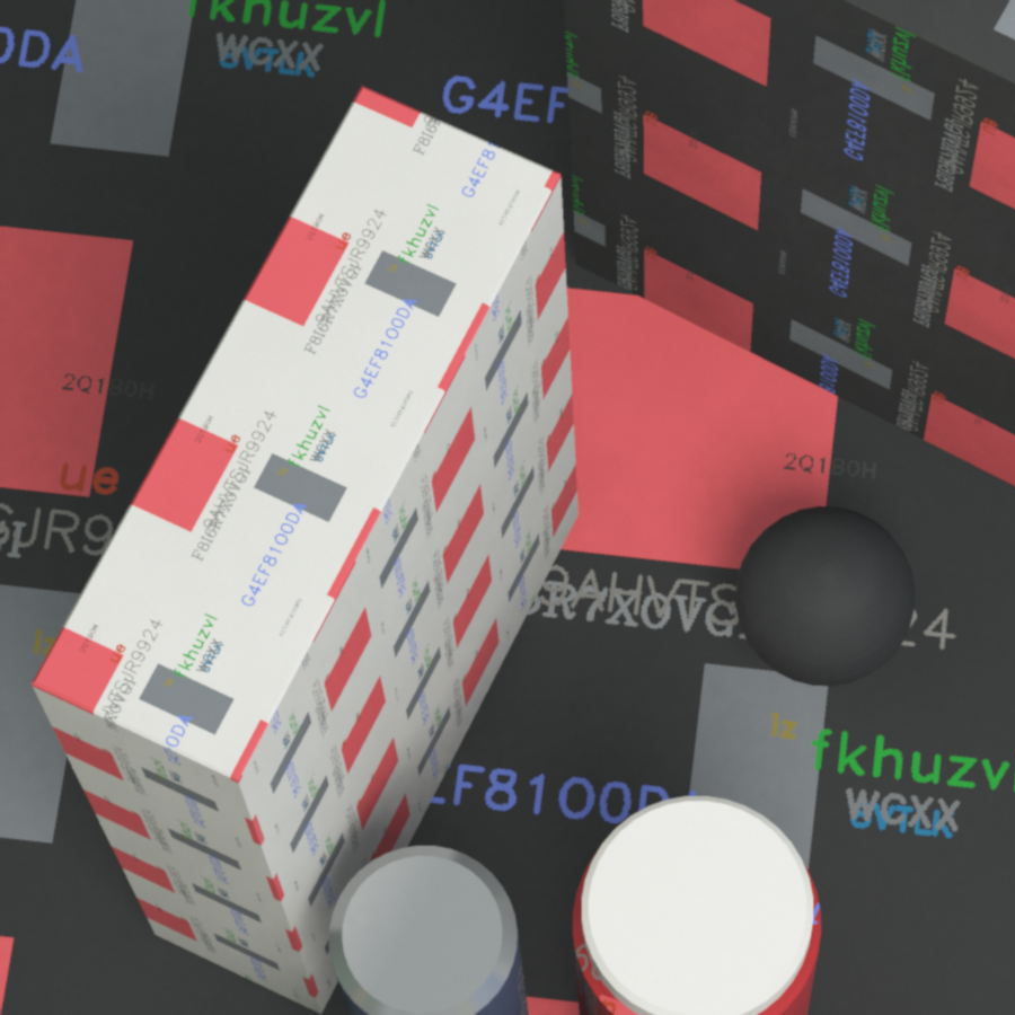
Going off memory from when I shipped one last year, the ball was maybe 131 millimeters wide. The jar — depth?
about 1151 millimeters

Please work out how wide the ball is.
about 55 millimeters

